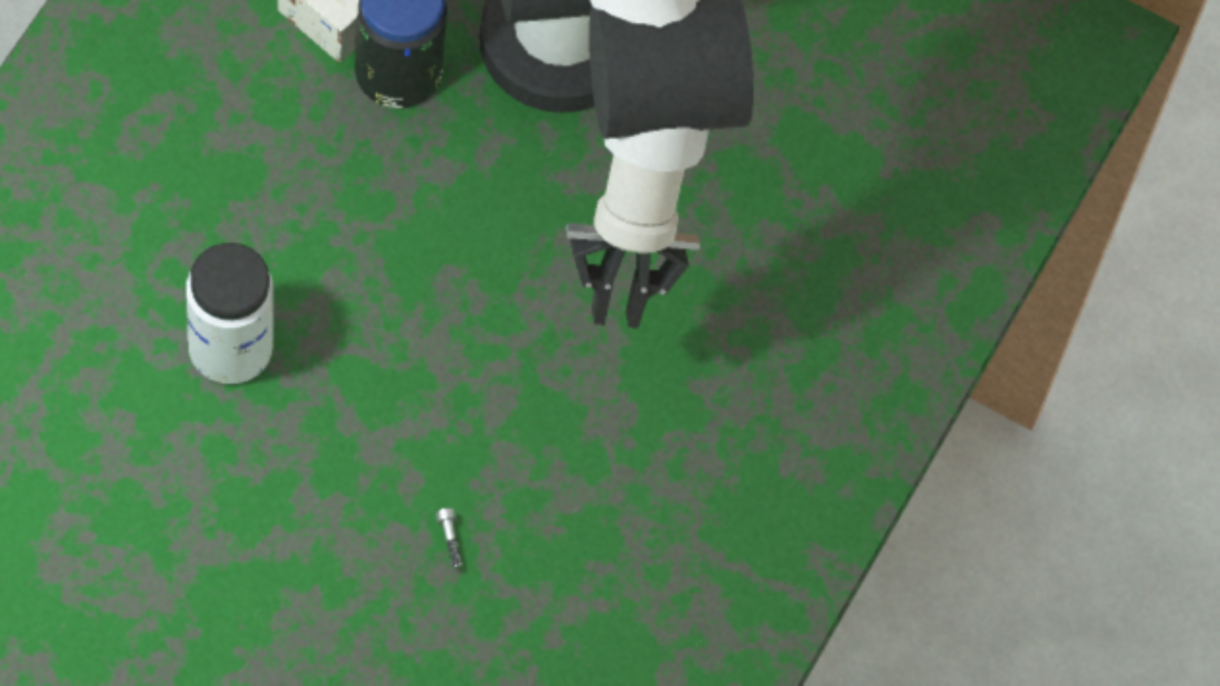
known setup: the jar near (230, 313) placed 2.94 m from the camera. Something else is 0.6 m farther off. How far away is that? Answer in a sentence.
Going by the figure you gave, it's 3.54 m.
